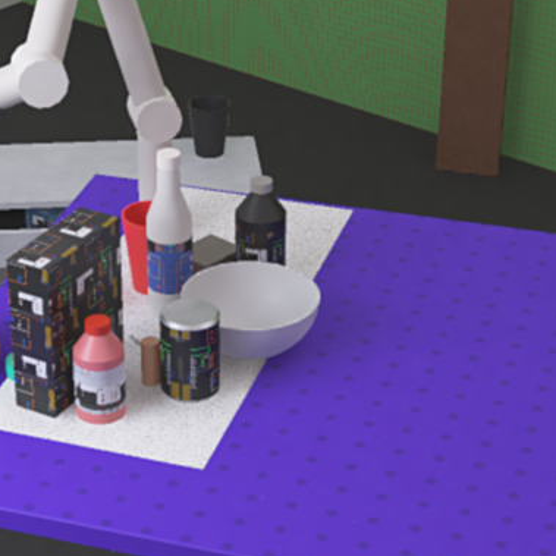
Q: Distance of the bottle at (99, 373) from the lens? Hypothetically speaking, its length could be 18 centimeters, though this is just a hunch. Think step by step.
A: Actual size ~ 13.5 cm
Opposite edges: (97, 315), (101, 424)
Apparent size = sqrt((101 - 97)**2 + (424 - 315)**2) = 109 px
Focal length ~ 1730 px
Depth = focal length * actual size / apparent size = 1730 * 13.5 / 109 = 214.3 cm
